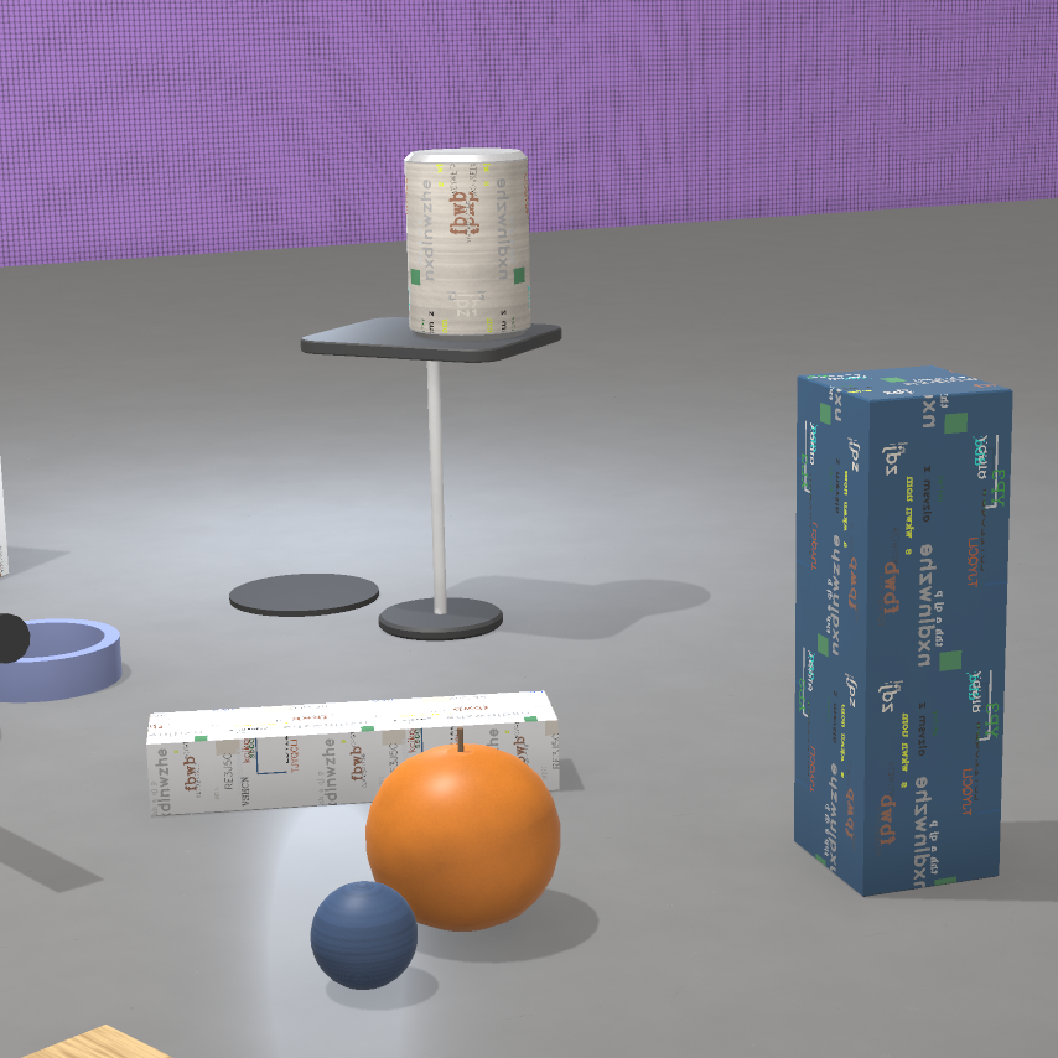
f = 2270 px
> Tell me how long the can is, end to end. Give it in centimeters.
11.2 cm
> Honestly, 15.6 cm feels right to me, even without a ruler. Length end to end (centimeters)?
11.2 cm
